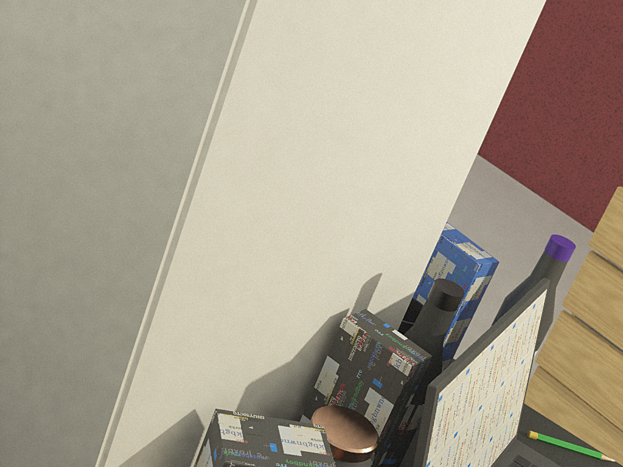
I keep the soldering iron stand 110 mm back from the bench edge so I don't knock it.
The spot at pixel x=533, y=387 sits 2307 mm from the camera.
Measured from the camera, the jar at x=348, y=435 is 924 mm away.
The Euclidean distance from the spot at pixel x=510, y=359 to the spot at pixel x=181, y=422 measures 397 mm.
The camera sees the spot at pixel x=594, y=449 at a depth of 1309 mm.
